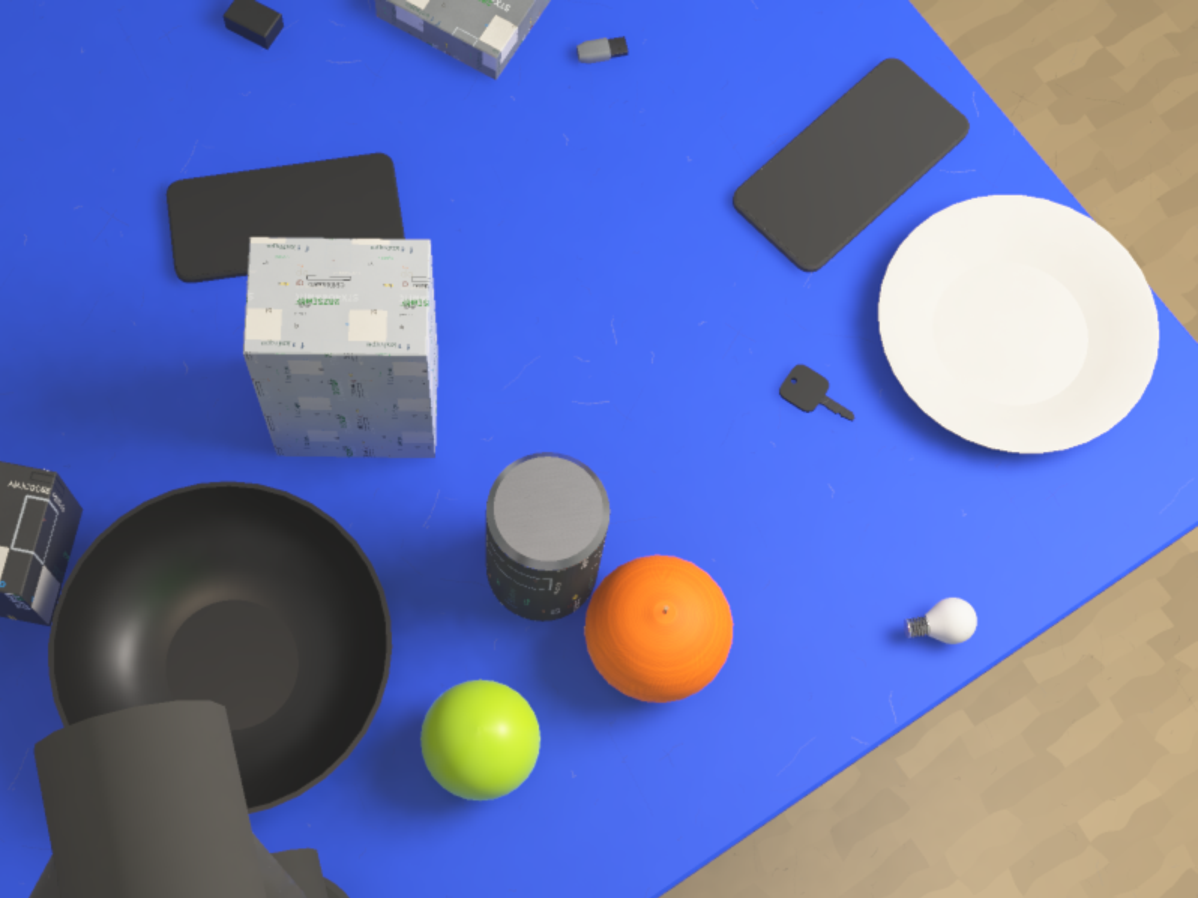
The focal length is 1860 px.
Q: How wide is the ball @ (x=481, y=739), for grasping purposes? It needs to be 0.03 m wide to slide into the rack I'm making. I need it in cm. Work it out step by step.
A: Depth ≈ 102.1 cm
Opposite edges: (421, 740), (539, 740)
Size in the image = 539 − 421 = 118 px
Physical size = depth × size in the image / focal length = 102.1 × 118 / 1860 = 6.5 cm
